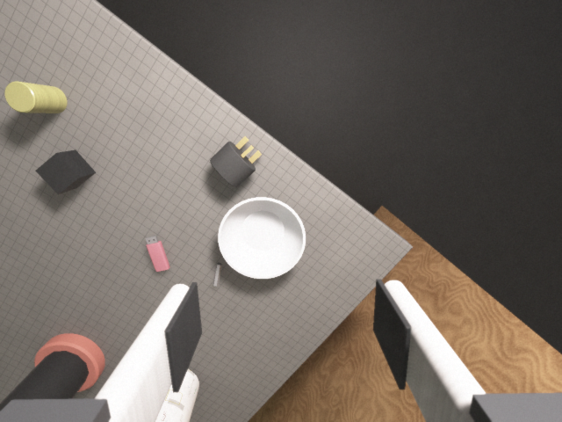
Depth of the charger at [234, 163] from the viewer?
34 centimeters.
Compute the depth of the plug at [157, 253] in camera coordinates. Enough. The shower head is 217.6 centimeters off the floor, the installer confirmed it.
40 centimeters.
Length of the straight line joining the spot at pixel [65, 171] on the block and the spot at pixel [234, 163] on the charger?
19 centimeters.
